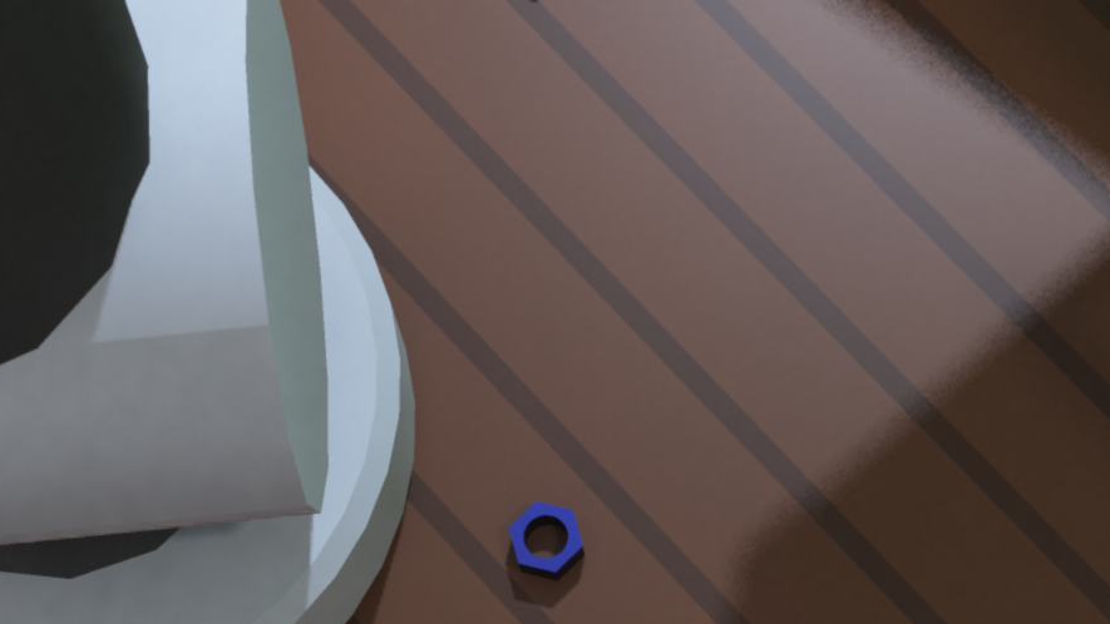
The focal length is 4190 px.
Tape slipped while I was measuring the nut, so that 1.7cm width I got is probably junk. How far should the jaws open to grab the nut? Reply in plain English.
Roughly 1.3cm.
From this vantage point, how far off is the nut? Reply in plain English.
Close to 80.8cm.
